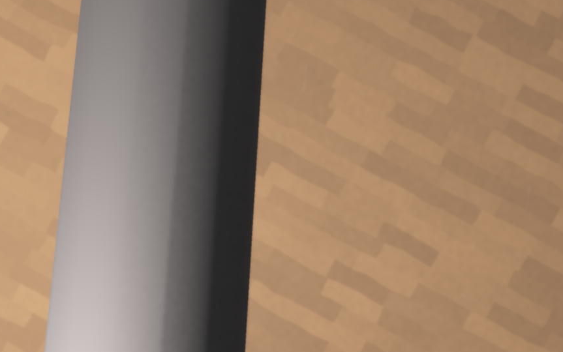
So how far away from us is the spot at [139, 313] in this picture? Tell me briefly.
The spot at [139, 313] is at a depth of 0.33 m.
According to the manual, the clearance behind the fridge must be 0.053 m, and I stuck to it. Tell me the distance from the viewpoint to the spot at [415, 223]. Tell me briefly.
The distance from the camera to the spot at [415, 223] is 0.909 m.
